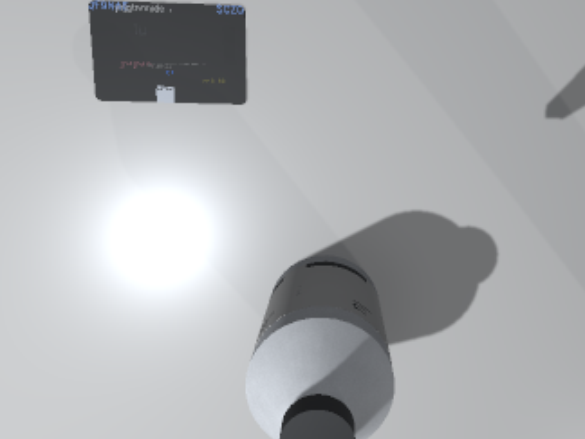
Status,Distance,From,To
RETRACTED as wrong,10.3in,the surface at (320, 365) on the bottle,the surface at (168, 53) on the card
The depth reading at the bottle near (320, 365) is 10.5in.
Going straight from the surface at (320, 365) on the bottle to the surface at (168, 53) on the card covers 8.1in.
